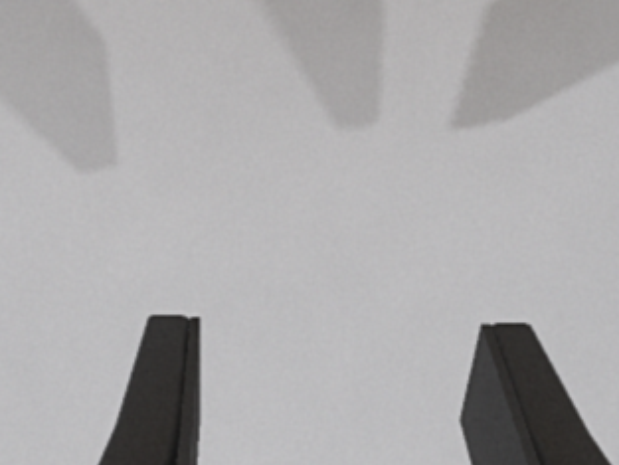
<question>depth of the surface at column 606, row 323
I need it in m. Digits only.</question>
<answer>0.189</answer>
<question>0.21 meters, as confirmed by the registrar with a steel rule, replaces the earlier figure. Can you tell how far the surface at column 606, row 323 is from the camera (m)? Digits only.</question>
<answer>0.21</answer>
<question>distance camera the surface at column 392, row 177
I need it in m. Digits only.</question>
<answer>0.179</answer>
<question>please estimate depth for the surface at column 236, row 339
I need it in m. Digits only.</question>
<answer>0.189</answer>
